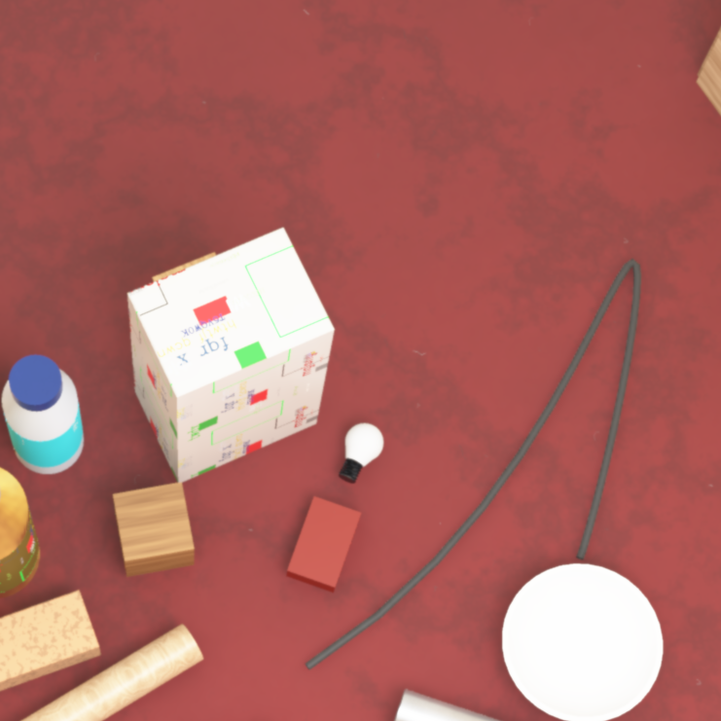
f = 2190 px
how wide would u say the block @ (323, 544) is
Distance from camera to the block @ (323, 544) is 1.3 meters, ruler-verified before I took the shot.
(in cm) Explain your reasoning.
Depth = 130.0 cm (as stated)
Endpoints: (300, 536), (347, 552)
Apparent size = √((347 - 300)² + (552 - 536)²) = 50 px
Real size = depth × apparent size / focal length = 130.0 × 50 / 2190 = 3.0 cm
